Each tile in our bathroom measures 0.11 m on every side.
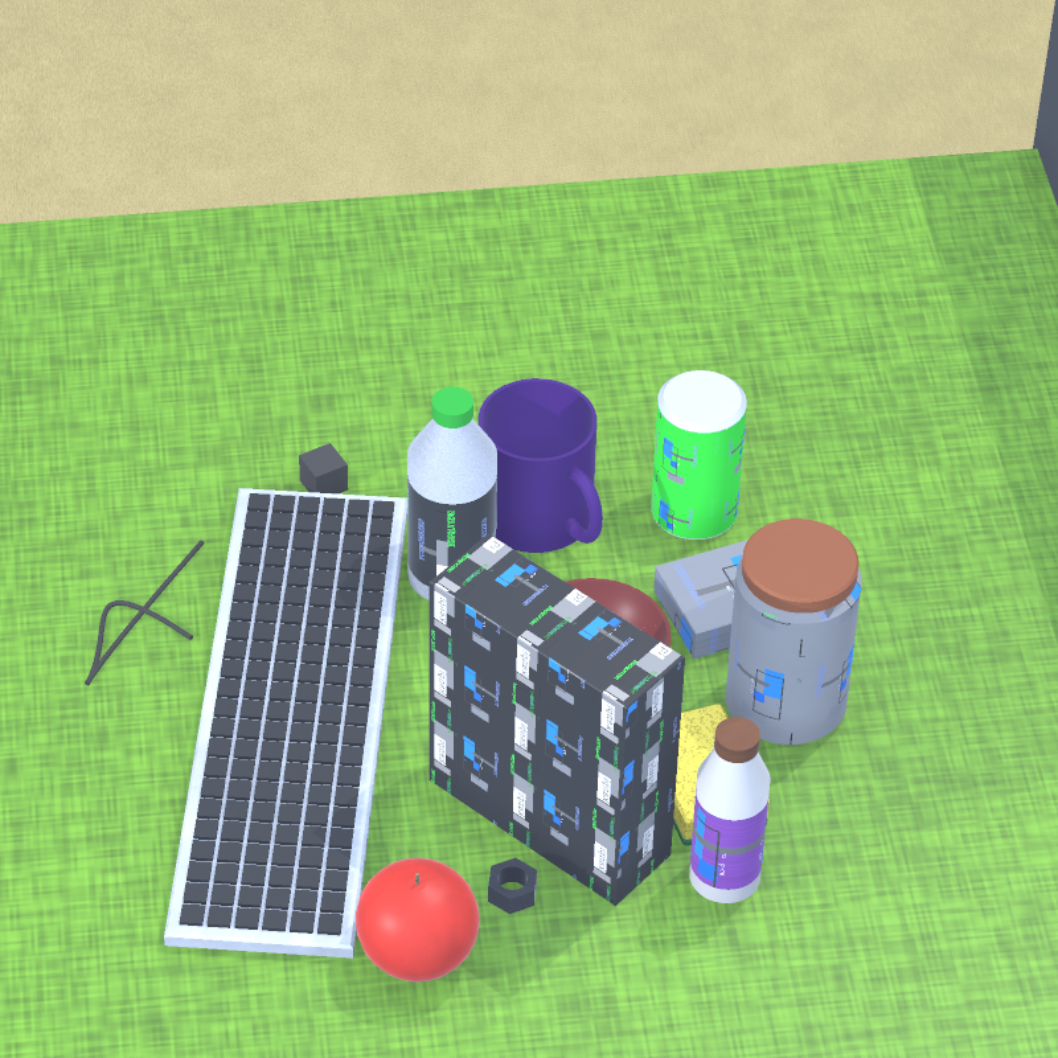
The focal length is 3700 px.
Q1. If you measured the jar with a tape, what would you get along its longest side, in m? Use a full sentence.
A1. The longest visible dimension of the jar is 0.17 m.

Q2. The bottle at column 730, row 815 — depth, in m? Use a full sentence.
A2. The camera is separated from the bottle at column 730, row 815 by 2.49 m.

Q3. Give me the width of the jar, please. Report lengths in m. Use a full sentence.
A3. Width-wise, the jar comes in at 0.08 m.

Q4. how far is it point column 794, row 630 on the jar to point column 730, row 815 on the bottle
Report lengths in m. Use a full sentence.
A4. Going straight from point column 794, row 630 on the jar to point column 730, row 815 on the bottle covers 0.15 m.

